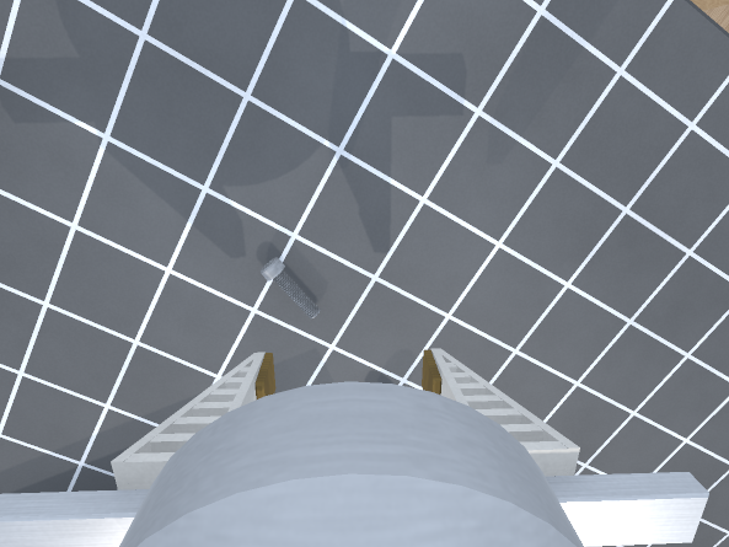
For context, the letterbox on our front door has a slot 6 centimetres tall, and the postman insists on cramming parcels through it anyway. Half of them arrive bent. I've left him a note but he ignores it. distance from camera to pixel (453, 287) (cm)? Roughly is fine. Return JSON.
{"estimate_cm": 16}

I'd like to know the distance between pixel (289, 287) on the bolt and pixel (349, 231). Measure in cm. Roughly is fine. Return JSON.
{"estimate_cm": 3}

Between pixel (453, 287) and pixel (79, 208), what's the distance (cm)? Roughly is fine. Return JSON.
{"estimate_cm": 13}

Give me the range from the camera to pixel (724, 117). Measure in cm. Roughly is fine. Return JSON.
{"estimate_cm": 14}

